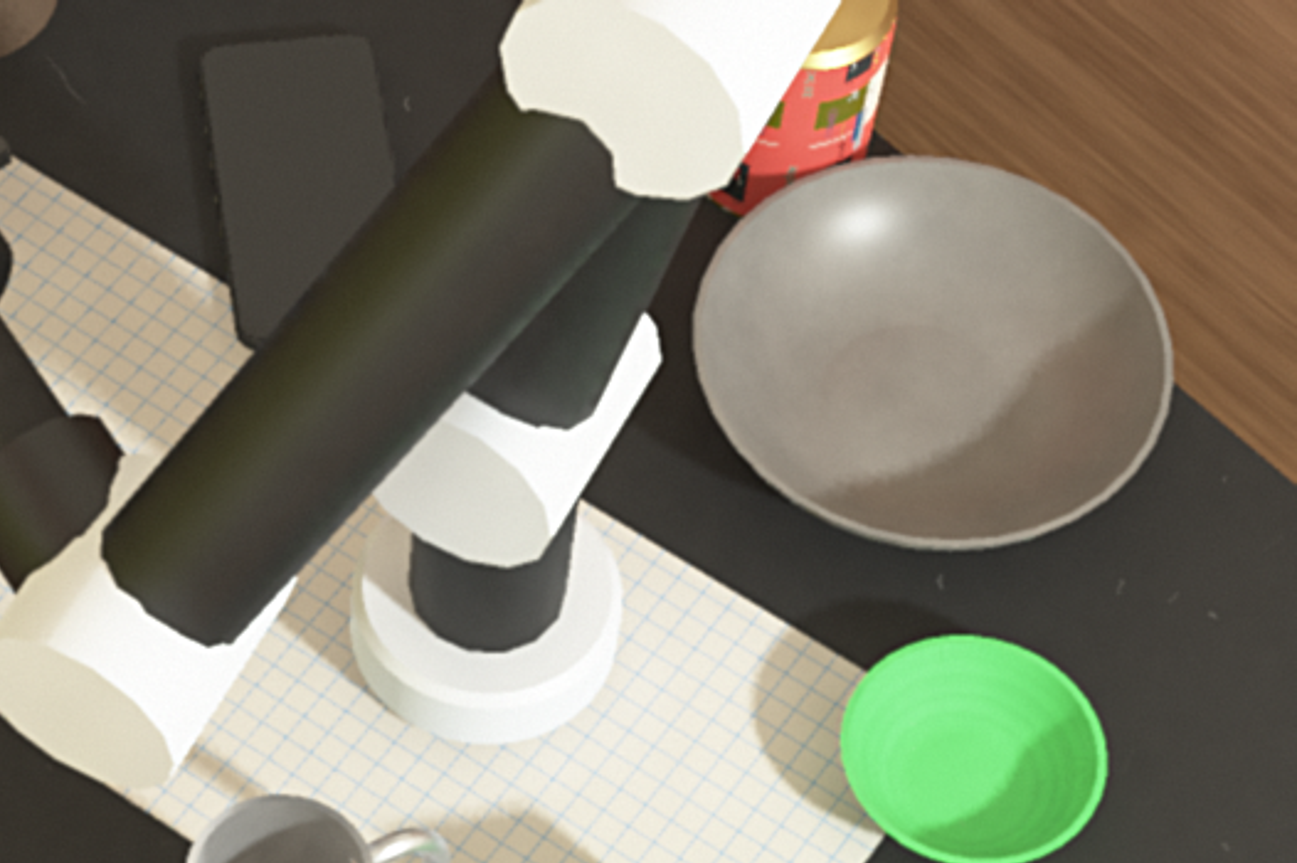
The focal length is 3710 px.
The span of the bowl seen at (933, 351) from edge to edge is 0.6 feet.
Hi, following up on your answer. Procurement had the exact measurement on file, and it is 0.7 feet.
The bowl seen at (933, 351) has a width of 0.7 feet.
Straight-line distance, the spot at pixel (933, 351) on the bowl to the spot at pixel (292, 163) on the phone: 1 foot.
